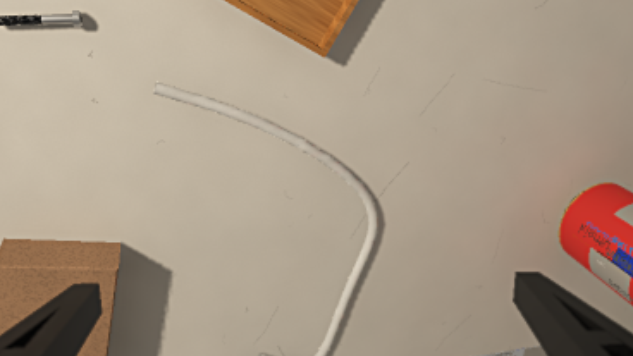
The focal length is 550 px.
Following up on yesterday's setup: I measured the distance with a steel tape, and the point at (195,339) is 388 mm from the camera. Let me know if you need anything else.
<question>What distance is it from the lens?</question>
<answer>388 mm.</answer>
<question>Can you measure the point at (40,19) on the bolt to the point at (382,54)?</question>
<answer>190 mm</answer>
